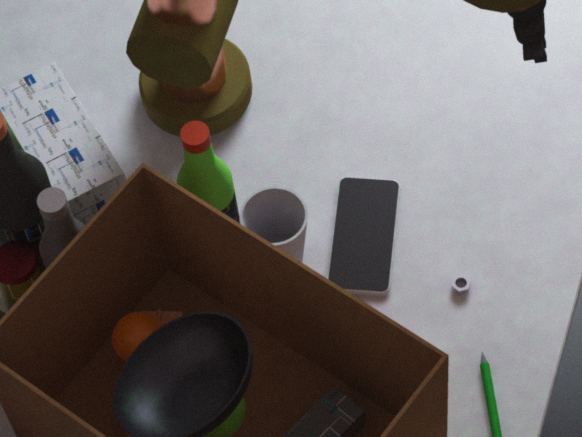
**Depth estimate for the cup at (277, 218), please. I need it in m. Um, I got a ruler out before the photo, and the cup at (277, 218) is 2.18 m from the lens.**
2.18 m

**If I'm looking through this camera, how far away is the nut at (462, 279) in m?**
2.16 m

